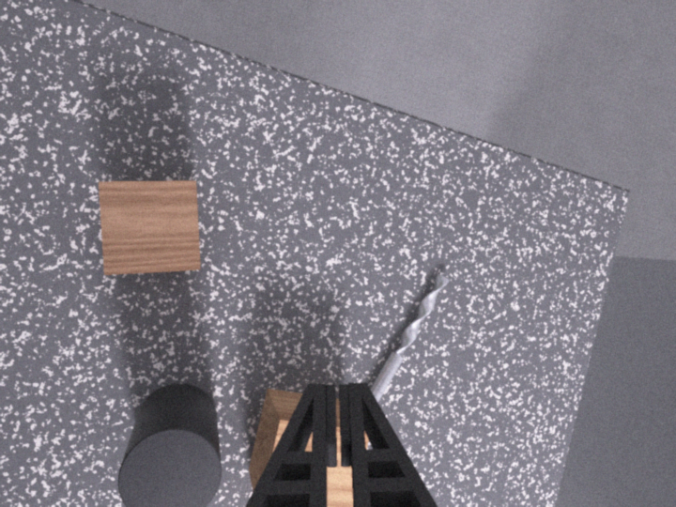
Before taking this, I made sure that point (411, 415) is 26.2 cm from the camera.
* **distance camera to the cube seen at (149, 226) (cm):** 18.9
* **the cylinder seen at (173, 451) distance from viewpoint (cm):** 17.8
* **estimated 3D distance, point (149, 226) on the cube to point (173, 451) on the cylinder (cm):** 8.3
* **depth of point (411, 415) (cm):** 26.2
